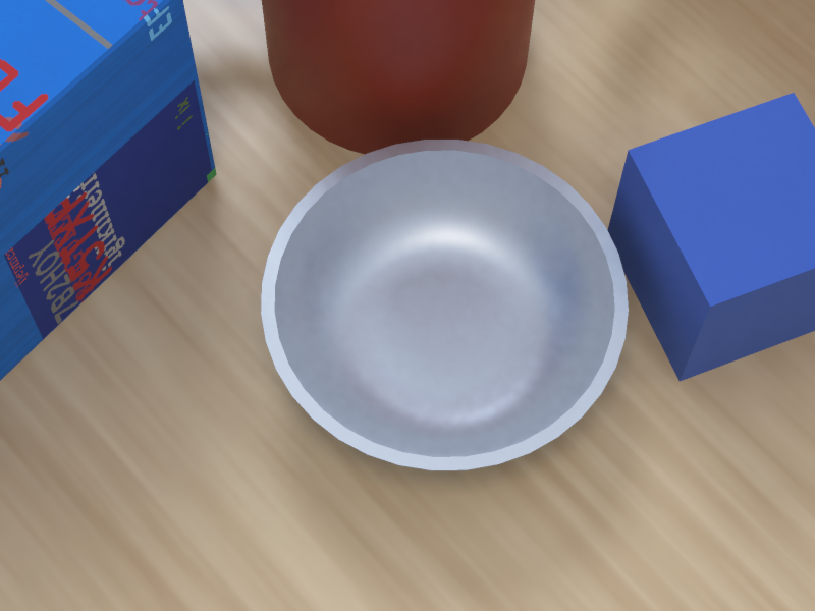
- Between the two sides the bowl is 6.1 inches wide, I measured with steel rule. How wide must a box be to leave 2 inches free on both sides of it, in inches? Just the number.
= 10.1
